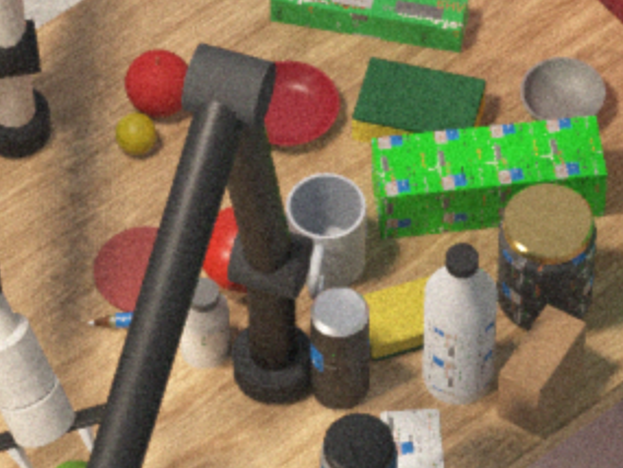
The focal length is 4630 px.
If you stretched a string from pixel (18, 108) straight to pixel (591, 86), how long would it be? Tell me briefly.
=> The distance from pixel (18, 108) to pixel (591, 86) is 1.8 feet.
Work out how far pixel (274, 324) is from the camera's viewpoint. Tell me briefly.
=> The distance from the camera to pixel (274, 324) is 13.7 feet.
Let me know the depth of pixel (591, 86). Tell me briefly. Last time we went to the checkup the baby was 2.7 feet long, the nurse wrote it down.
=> The depth of pixel (591, 86) is 14.6 feet.
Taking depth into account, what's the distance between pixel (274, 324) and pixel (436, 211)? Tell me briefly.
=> Going straight from pixel (274, 324) to pixel (436, 211) covers 0.8 feet.
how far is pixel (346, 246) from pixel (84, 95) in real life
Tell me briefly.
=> From pixel (84, 95) to pixel (346, 246) it is 1.1 feet.
